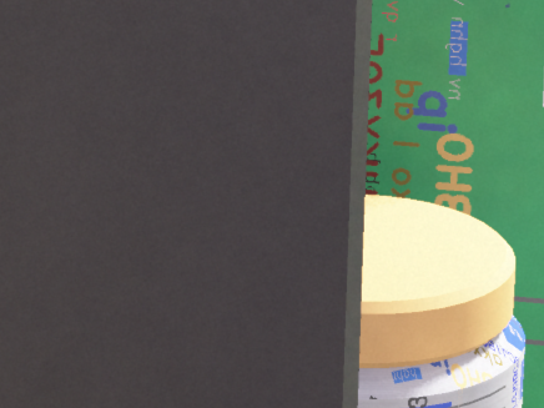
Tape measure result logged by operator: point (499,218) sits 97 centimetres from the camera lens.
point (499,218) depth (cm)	97
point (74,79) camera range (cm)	70
